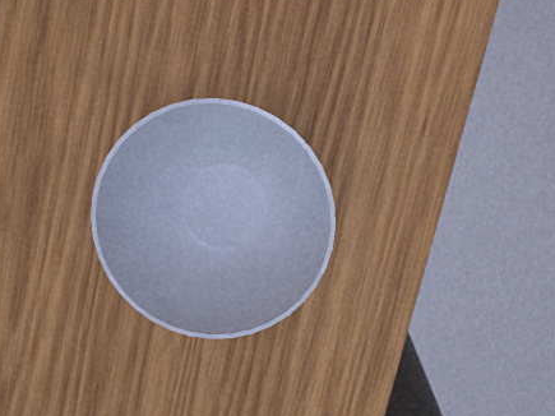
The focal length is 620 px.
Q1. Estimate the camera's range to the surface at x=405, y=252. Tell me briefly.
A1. 45 cm.

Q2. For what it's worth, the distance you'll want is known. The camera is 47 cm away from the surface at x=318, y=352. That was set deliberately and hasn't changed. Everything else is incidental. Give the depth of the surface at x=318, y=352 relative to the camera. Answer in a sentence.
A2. The stated value is 47 cm.

